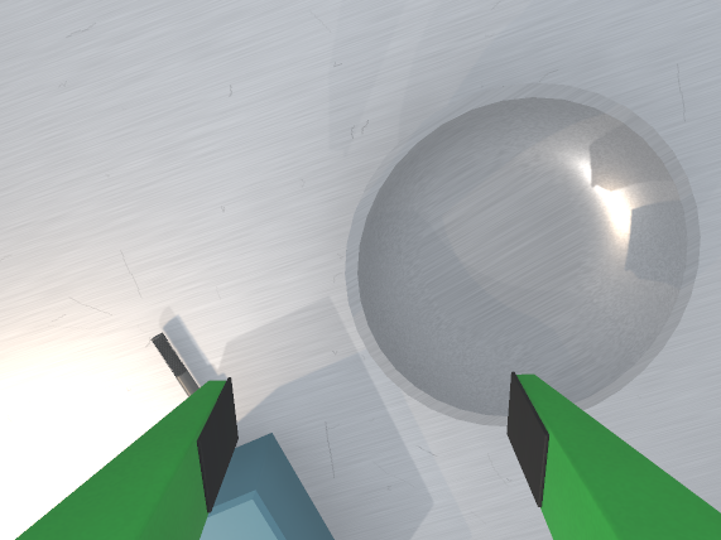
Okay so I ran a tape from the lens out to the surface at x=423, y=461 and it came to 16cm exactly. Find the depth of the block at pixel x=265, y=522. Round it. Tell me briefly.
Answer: It's 13cm away.
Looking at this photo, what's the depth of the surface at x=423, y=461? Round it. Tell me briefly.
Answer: It's 16cm away.
